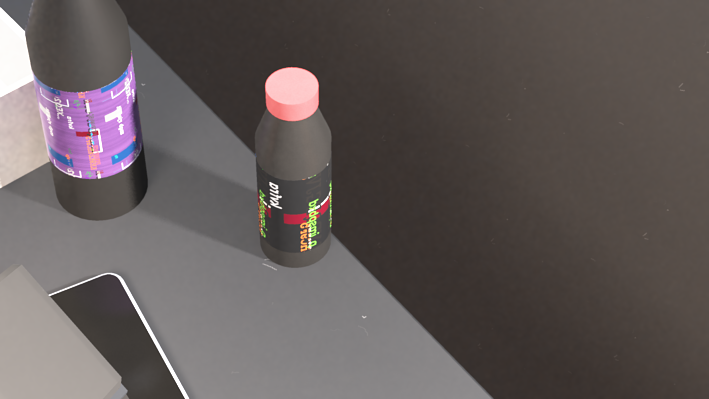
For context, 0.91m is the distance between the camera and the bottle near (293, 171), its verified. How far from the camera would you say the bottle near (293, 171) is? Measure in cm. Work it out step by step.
Distance from the camera = 91.0 cm (your figure)
No estimate is needed, so the answer is 91.0 cm.
